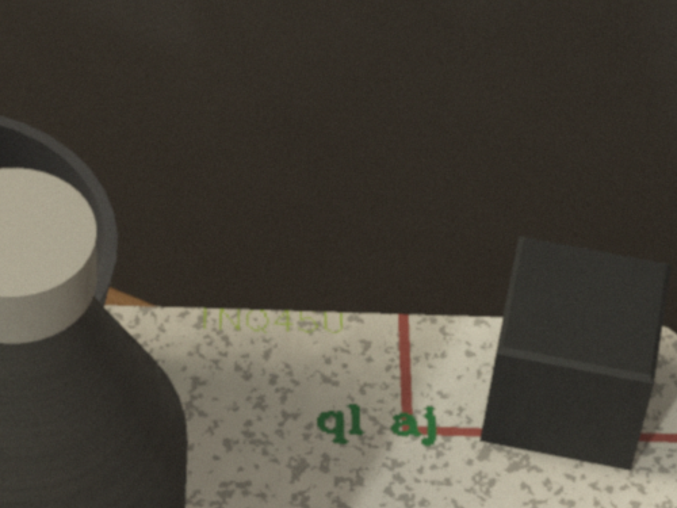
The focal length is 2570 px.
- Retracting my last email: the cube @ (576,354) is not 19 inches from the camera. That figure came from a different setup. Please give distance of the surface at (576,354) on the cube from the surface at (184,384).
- 4.2 inches
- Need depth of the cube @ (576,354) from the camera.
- 25.6 inches
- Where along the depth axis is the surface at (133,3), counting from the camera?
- 44.9 inches
